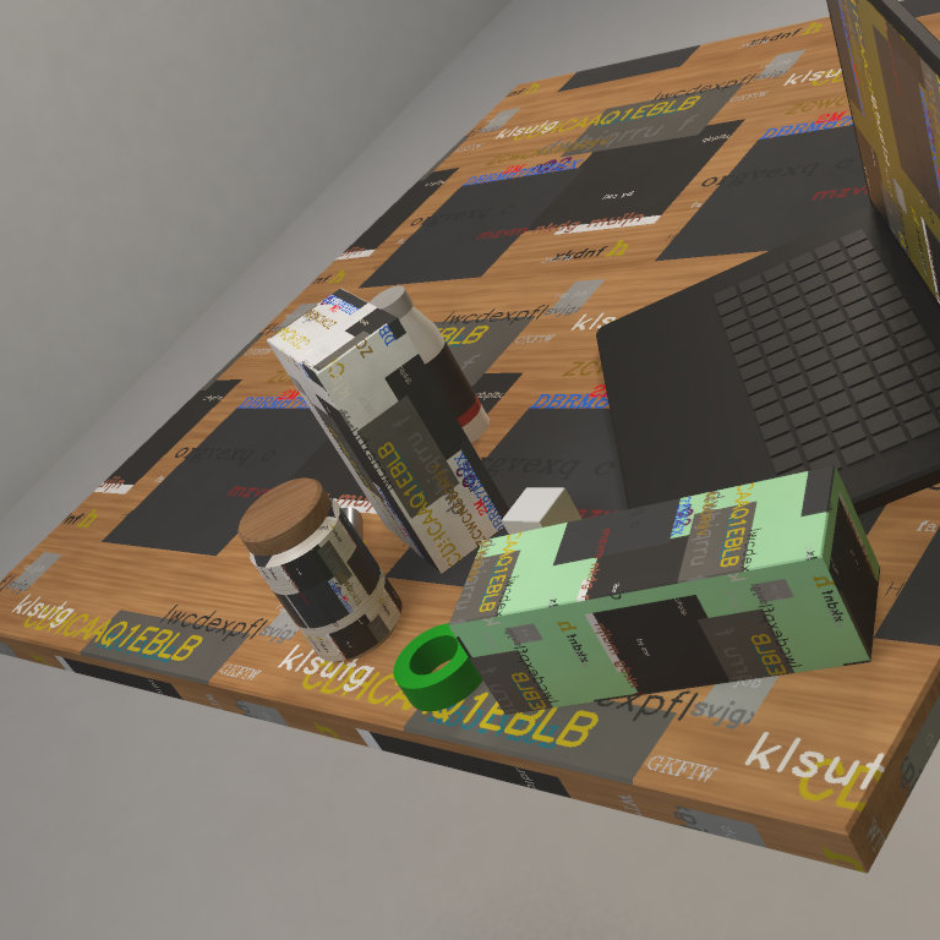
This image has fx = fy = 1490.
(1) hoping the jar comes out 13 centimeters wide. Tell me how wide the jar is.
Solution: roughly 6 centimeters
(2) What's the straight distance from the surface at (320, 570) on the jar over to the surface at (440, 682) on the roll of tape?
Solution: roughly 11 centimeters
